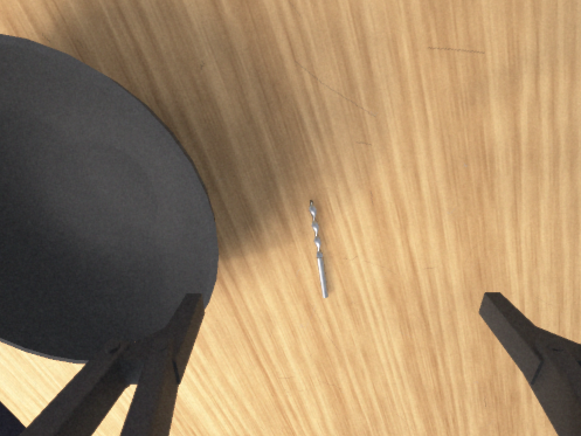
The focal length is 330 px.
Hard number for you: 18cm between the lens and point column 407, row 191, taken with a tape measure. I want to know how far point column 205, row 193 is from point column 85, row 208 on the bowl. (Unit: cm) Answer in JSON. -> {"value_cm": 10.3}
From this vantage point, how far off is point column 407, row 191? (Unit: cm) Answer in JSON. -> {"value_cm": 18}
